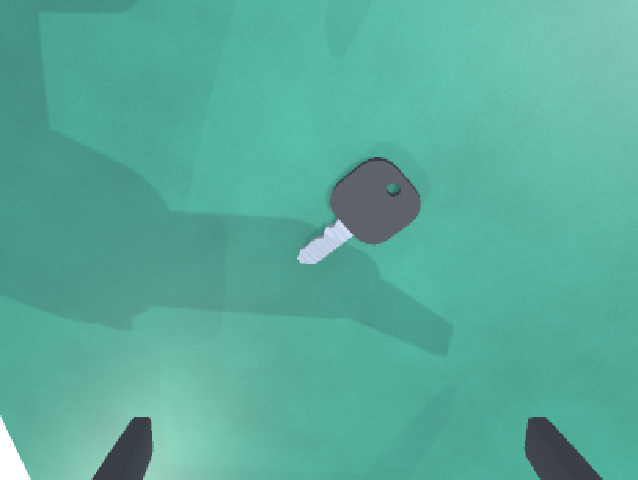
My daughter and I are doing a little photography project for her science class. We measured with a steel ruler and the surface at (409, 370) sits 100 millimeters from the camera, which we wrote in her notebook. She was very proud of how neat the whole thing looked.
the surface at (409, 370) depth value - 100 millimeters
